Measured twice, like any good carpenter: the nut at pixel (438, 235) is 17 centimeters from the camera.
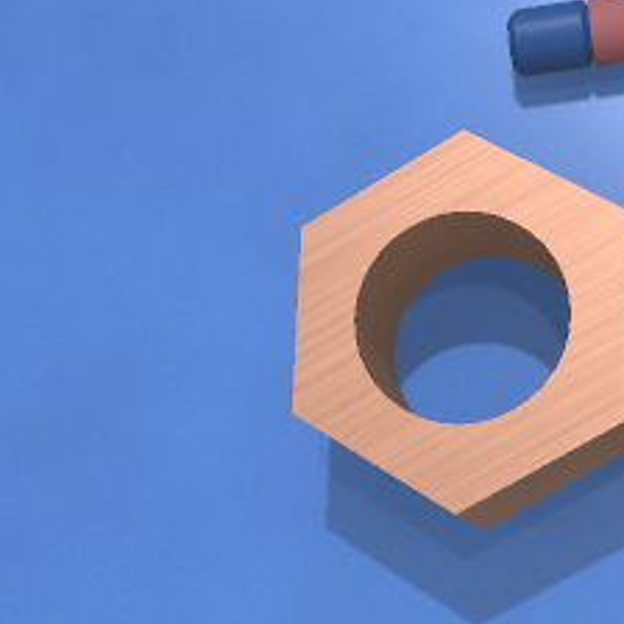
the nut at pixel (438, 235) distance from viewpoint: 17 centimeters.
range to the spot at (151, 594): 18 centimeters.
